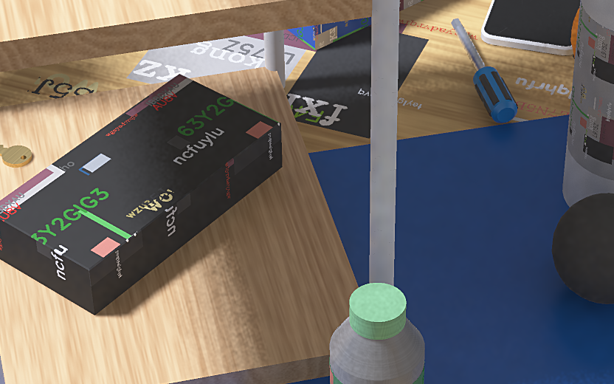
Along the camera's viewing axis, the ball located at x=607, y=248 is 1.07m out.
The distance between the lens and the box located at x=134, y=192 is 1.116m.
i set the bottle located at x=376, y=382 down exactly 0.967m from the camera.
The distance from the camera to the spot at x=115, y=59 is 1.317m.
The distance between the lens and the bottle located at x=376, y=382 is 0.967m.
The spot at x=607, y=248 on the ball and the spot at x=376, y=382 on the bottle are 0.186m apart.
